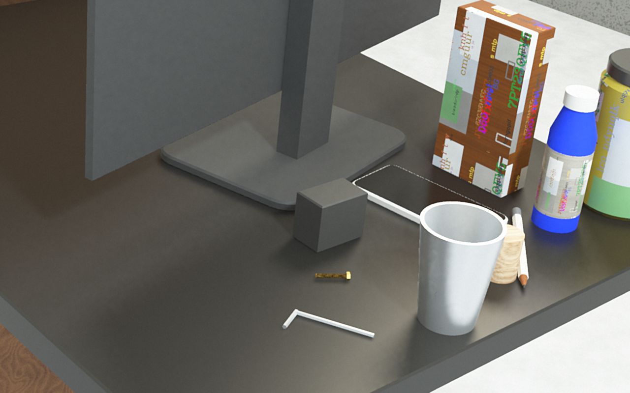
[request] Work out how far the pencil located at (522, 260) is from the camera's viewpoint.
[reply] Measured from the camera, the pencil located at (522, 260) is 107.9 centimeters away.
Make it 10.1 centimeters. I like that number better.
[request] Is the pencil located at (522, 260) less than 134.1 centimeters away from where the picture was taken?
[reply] yep
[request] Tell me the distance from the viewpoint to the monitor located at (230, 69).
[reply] The distance between the lens and the monitor located at (230, 69) is 110 centimeters.
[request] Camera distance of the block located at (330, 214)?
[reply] The block located at (330, 214) sits 105.9 centimeters from the camera.
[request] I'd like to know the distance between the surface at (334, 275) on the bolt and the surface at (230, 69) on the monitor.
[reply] Between the surface at (334, 275) on the bolt and the surface at (230, 69) on the monitor, the distance is 21.2 centimeters.
